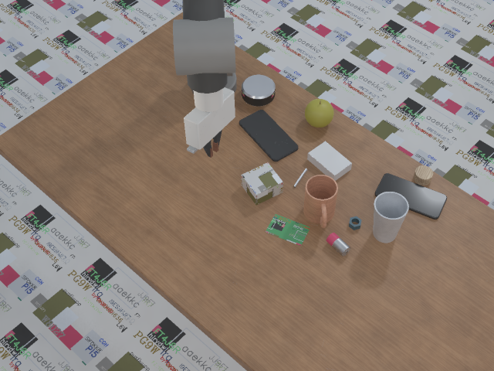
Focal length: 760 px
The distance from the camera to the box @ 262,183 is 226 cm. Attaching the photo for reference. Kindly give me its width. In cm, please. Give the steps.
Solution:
Distance from the camera = 226.0 cm (as stated)
Opposite edges: (246, 191), (278, 175)
Apparent size = √((278 − 246)² + (191 − 175)²) = 36 px
Real size = distance from the camera × apparent size / focal length = 226.0 × 36 / 760 = 10.7 cm
